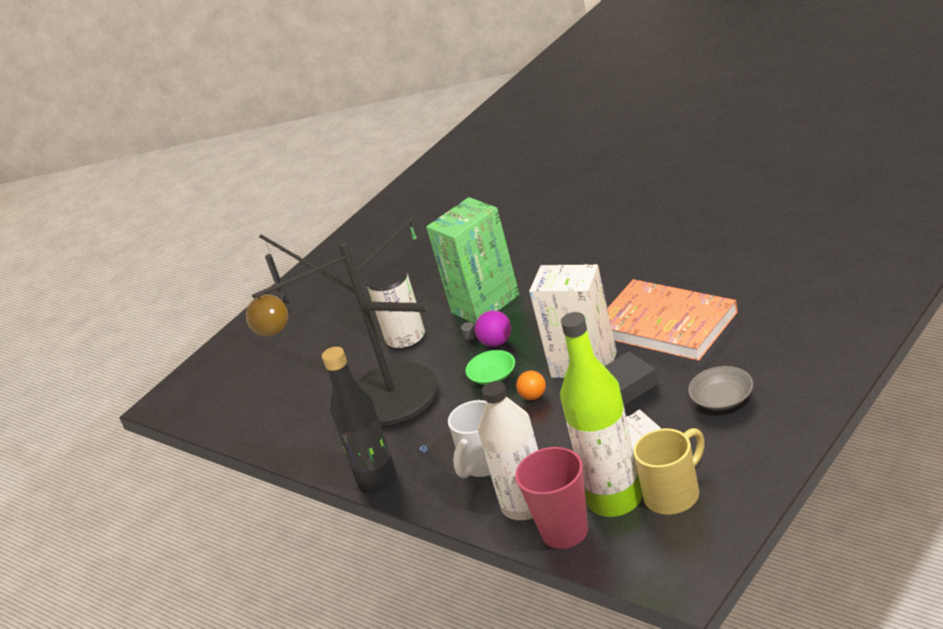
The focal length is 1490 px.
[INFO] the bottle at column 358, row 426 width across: 0.06 m.
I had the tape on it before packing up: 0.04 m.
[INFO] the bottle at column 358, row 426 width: 0.04 m.
